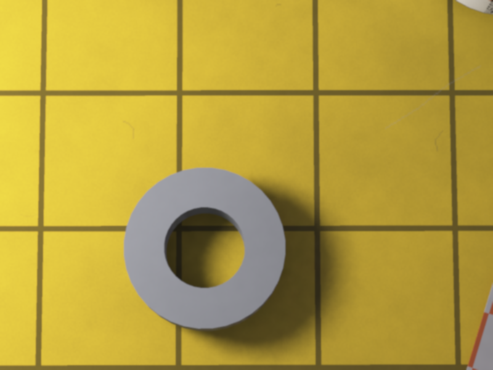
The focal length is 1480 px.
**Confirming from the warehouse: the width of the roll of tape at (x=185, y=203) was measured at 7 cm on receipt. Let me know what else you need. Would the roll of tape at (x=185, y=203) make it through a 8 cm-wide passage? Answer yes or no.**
yes

